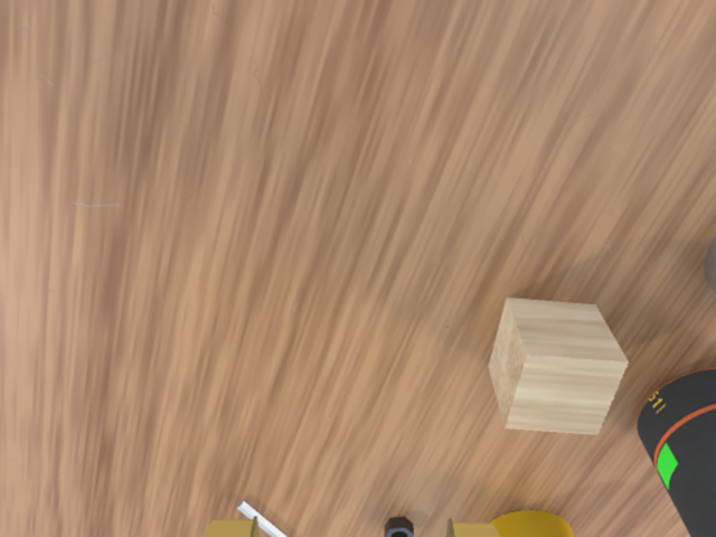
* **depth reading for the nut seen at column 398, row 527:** 0.294 metres
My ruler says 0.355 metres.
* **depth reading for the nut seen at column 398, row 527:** 0.355 metres
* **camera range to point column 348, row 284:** 0.275 metres
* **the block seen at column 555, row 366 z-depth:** 0.245 metres
